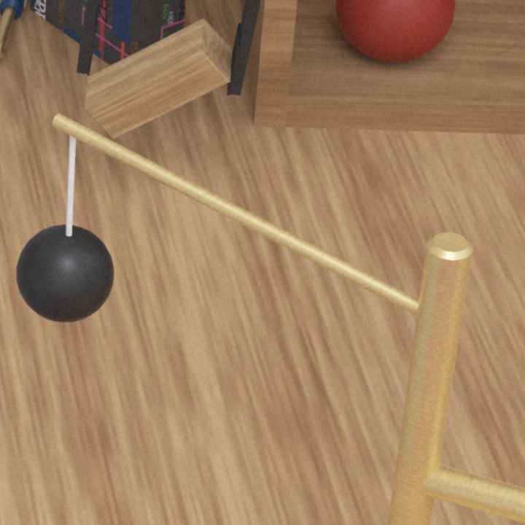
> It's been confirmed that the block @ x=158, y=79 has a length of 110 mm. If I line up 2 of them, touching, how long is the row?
220 mm
